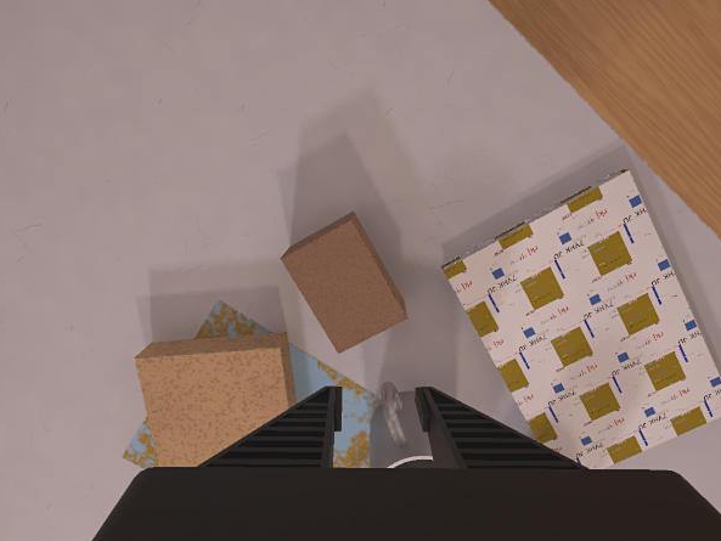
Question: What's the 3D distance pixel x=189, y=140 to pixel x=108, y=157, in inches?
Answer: 2.8in

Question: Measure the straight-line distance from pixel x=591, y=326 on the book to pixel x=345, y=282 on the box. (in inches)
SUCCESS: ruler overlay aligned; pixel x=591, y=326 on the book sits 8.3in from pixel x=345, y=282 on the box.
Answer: 8.3in

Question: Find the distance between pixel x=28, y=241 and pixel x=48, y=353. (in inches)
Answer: 4.1in

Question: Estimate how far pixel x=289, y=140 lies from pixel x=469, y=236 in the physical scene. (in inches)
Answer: 6.6in

